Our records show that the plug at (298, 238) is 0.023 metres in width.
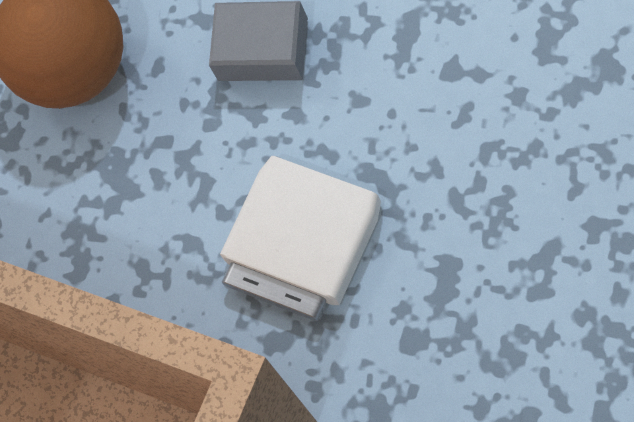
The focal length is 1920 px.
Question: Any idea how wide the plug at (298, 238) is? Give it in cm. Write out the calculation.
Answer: True size ≈ 2.3 cm (as stated)
Answer: 2.3 cm
